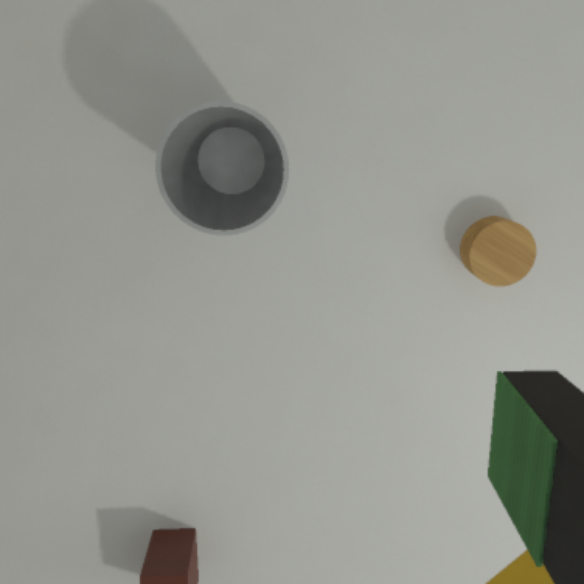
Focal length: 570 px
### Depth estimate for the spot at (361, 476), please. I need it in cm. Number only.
46.9

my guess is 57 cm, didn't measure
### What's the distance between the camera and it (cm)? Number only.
46.9

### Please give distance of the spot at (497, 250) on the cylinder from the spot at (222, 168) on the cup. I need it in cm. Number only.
20.1

